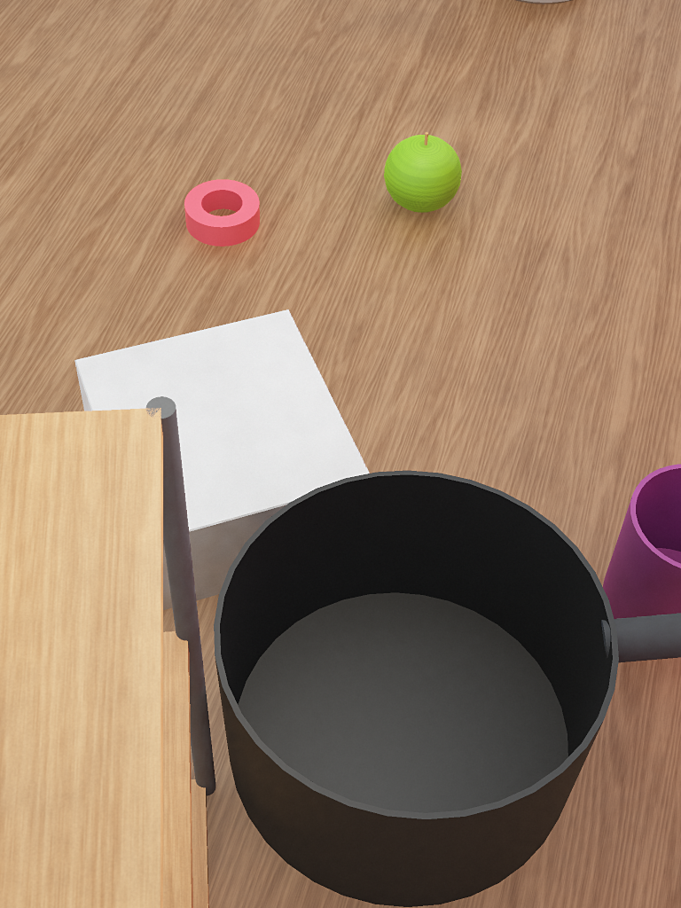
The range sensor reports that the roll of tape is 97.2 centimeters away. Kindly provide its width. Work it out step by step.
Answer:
Distance from the camera = 97.2 cm (from the question)
Edges: (185, 212), (259, 212)
Apparent size = 259 - 185 = 74 px
Focal length ≈ 1260 px
Actual size = distance from the camera · apparent size / focal length = 97.2 · 74 / 1260 = 5.7 cm
